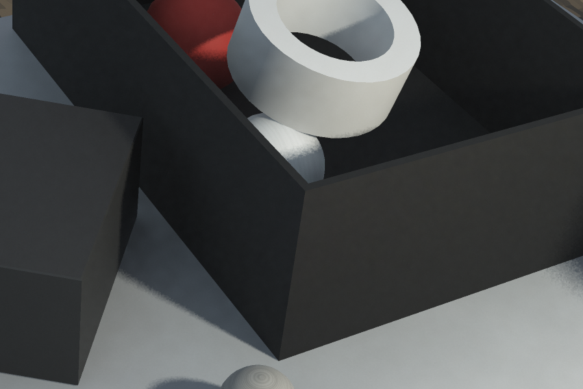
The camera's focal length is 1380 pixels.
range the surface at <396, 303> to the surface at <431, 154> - 10.6 cm
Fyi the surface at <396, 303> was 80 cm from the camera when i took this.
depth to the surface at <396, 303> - 80 cm
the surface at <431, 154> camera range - 73.9 cm
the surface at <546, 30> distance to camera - 89.9 cm
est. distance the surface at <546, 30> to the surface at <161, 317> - 31.9 cm
